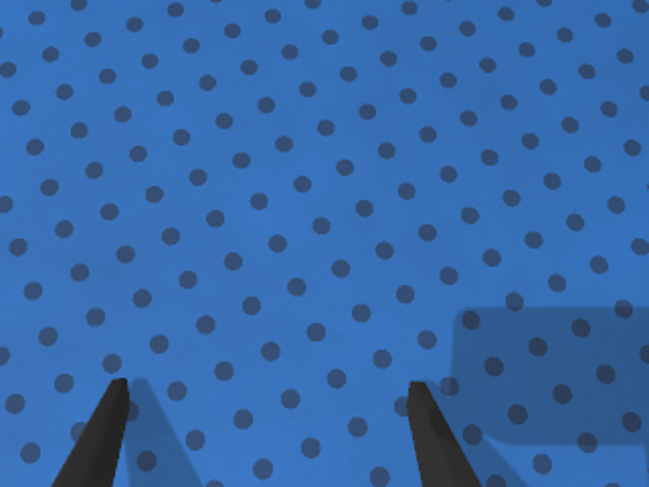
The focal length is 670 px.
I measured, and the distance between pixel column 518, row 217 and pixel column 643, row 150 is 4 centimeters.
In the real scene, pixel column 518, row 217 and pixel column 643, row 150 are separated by 4 centimeters, point to point.
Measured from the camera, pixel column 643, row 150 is 19 centimeters away.
